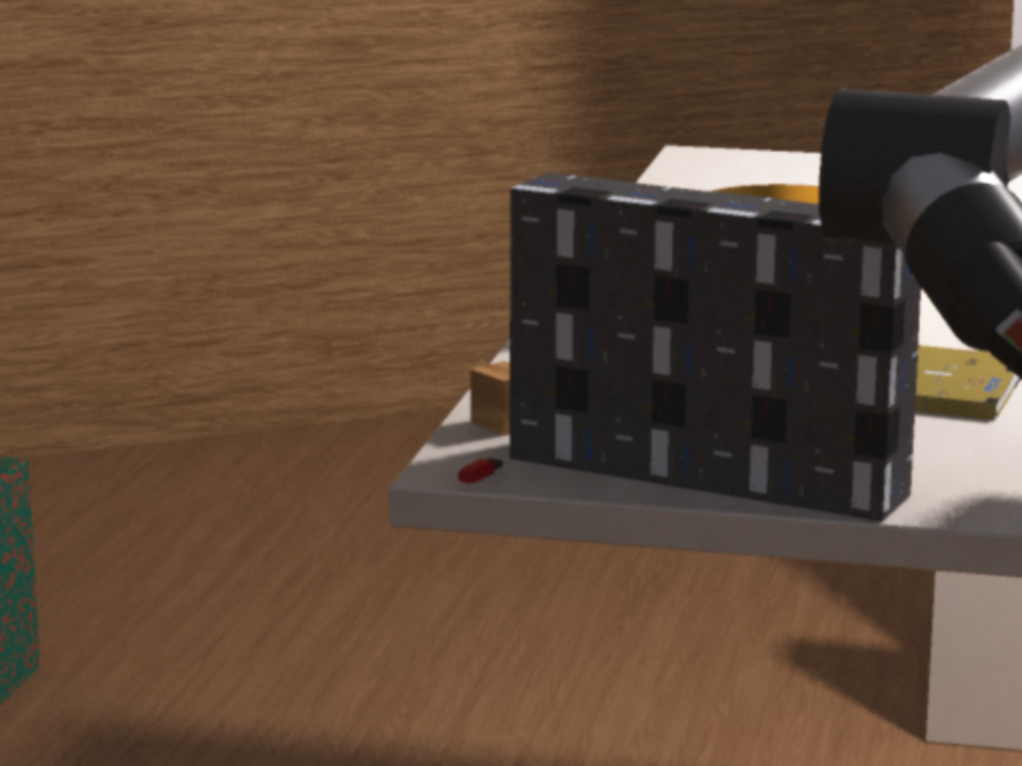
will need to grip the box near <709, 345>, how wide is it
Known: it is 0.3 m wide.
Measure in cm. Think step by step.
True size = 30.0 cm (given)
There's nothing to calculate: the width is 30.0 cm.
